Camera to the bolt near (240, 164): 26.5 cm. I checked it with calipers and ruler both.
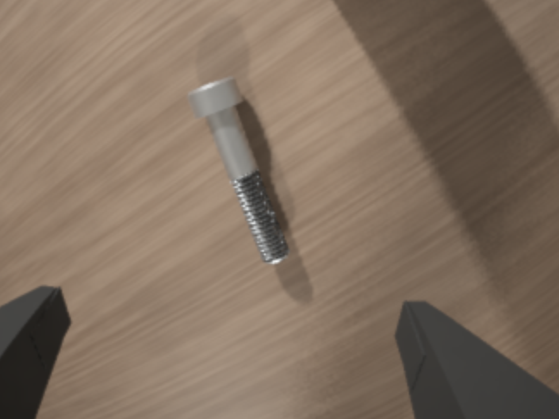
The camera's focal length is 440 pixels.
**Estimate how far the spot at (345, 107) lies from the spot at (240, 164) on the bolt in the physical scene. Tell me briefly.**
Straight line: 7.9 cm.

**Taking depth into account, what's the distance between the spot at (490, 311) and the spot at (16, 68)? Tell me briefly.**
Straight line: 42.1 cm.

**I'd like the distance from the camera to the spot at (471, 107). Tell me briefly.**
27.7 cm from the camera.

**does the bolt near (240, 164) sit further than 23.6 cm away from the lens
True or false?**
True.

